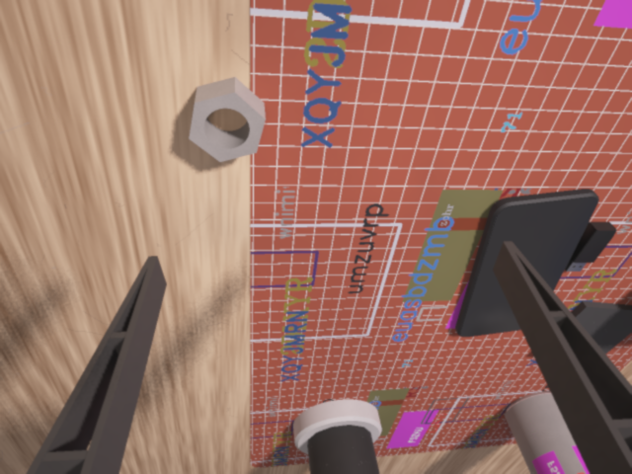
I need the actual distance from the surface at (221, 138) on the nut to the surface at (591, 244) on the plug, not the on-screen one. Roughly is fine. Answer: 10 inches.
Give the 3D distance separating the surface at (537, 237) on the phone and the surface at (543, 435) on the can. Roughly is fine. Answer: 10 inches.
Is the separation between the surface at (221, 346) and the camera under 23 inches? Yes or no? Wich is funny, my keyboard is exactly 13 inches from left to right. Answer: Yes.
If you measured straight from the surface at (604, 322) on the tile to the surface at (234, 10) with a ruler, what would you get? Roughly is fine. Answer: 15 inches.
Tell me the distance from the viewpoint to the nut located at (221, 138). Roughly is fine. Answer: 9 inches.
